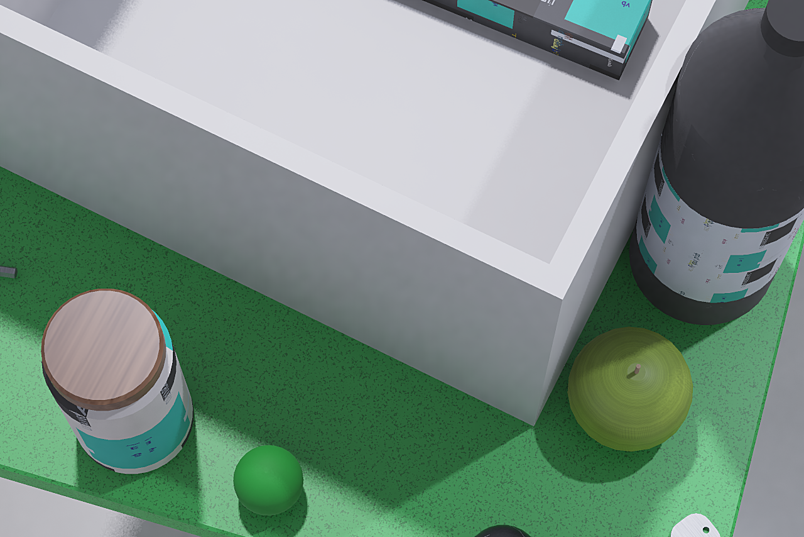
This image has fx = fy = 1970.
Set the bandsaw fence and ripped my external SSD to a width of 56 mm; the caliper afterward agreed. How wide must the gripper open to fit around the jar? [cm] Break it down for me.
Distance from the camera ≈ 103.5 cm
Opposite edges: (62, 411), (174, 350)
Span in the image = √((174 − 62)² + (411 − 350)²) = 128 px
Real span = distance from the camera × span in the image / focal length = 103.5 × 128 / 1970 = 6.7 cm
